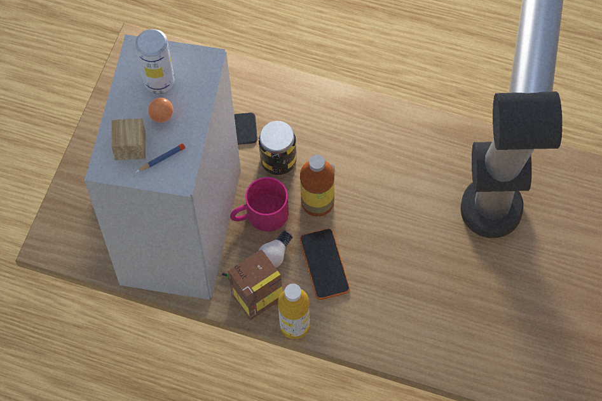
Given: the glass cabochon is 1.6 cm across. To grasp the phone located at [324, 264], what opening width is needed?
7 cm.
